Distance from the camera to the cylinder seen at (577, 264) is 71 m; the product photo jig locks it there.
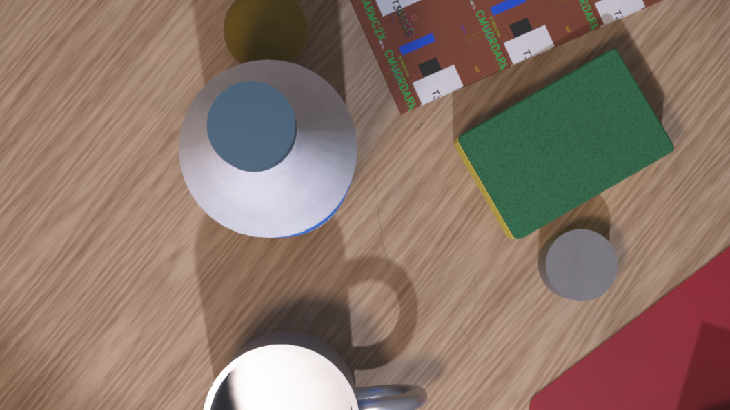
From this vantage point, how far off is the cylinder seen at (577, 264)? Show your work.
71 m can't be right, so I'll go by the picture.
Physical span ≈ 4.2 cm
Endpoints: (538, 264), (617, 264)
Span in the image = 617 − 538 = 79 px
Focal length ≈ 1300 px
Distance from the camera = focal length × physical span ÷ span in the image = 1300 × 4.2 ÷ 79 = 69.1 cm
